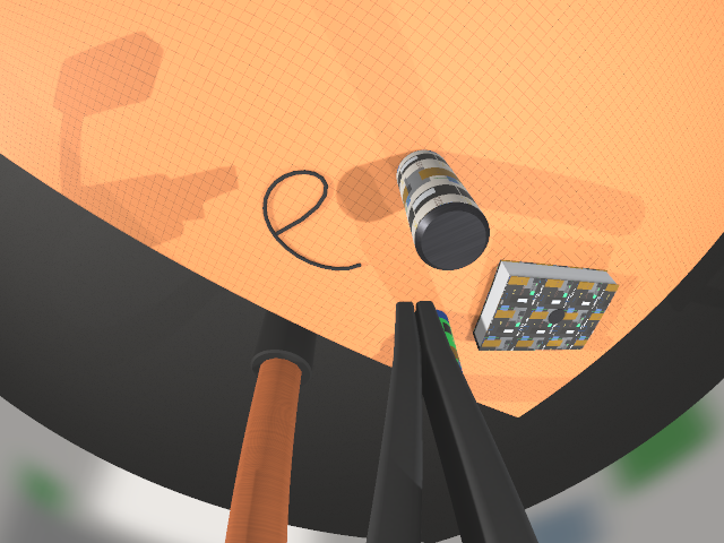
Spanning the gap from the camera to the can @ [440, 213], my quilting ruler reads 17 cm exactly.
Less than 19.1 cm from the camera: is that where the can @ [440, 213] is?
yes
